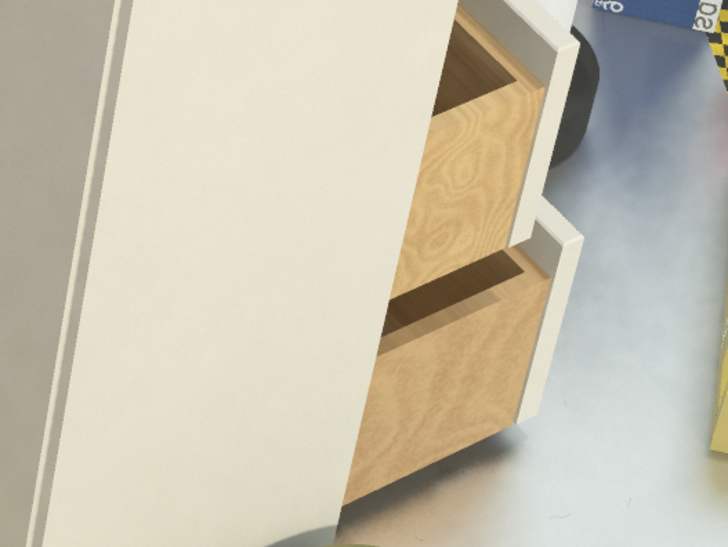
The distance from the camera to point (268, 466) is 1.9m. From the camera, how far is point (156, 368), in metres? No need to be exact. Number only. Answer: 1.8
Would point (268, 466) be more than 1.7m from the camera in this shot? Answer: yep
